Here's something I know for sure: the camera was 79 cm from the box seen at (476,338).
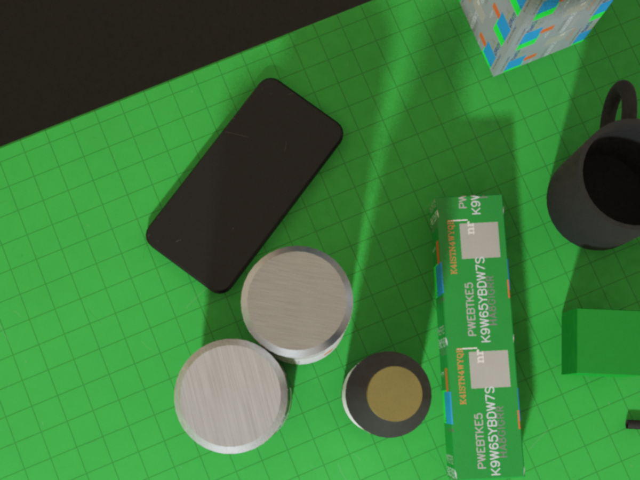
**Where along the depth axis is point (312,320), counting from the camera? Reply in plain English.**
The depth is 69.5 cm.

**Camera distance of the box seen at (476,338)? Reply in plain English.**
The camera is 79 cm from the box seen at (476,338).

